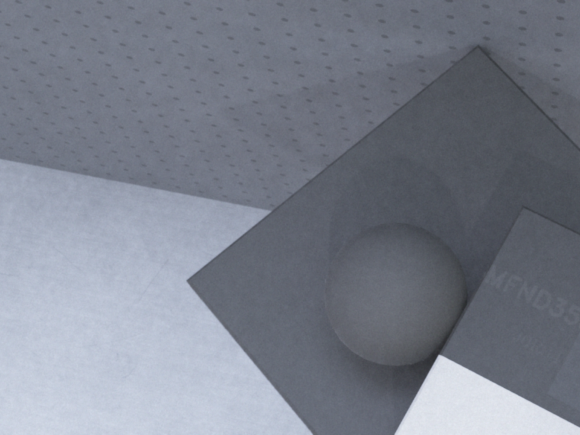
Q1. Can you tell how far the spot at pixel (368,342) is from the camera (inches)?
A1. Its depth is about 17 in.

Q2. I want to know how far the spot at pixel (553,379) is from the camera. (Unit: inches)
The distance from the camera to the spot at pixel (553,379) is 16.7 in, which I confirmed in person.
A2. That's 16.7 in.

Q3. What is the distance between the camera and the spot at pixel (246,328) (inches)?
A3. 18.5 in.

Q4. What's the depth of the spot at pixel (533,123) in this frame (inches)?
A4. Depth: 18.8 in.

